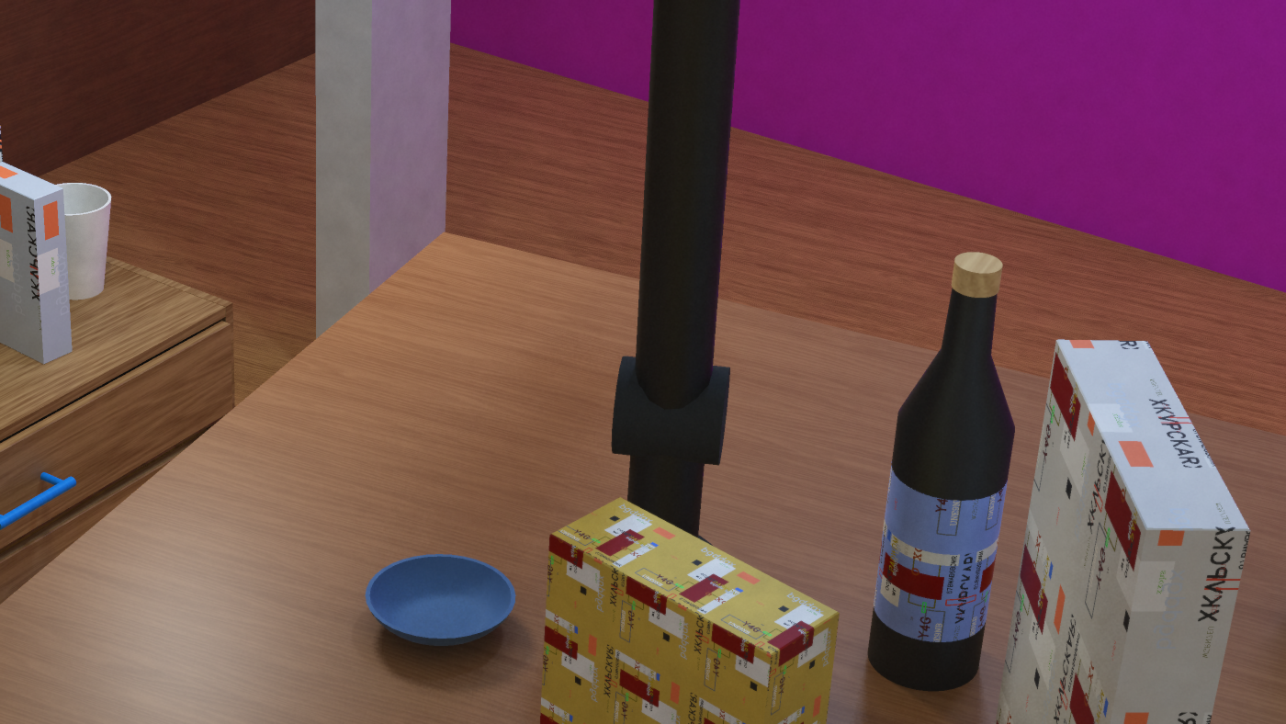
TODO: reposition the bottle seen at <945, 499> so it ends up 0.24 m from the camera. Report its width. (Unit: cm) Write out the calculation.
Depth ≈ 160.2 cm
Edge pixels: (892, 463), (1007, 478)
Apparent size = √((1007 − 892)² + (478 − 463)²) = 116 px
Focal length ≈ 2480 px
True size = depth × apparent size ÷ focal length = 160.2 × 116 ÷ 2480 = 7.5 cm
